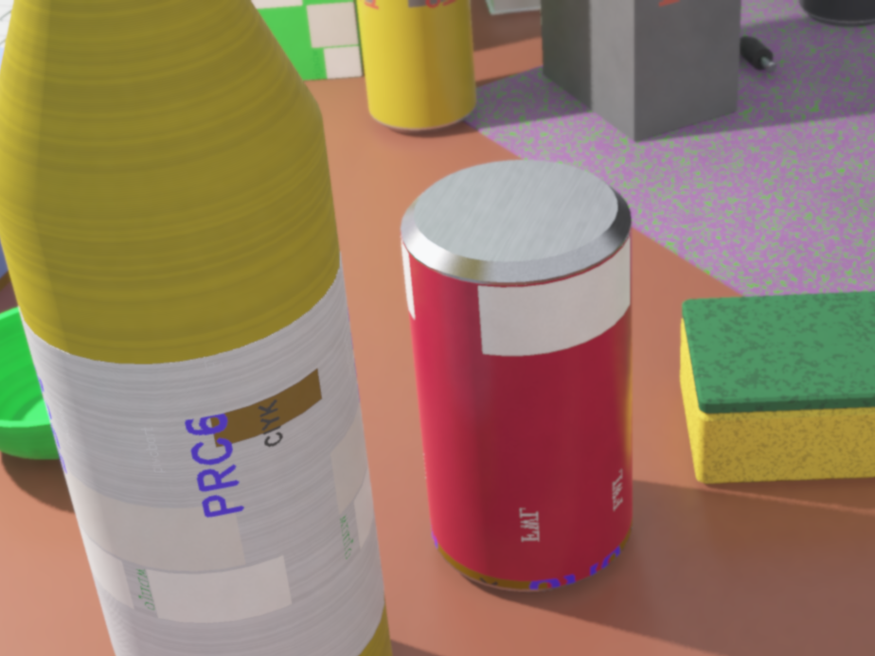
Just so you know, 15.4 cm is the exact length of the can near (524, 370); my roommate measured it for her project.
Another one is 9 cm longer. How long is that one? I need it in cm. That would be 24.4 cm.
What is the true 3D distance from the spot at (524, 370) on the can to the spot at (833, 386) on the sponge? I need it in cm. It comes to 14.7 cm.
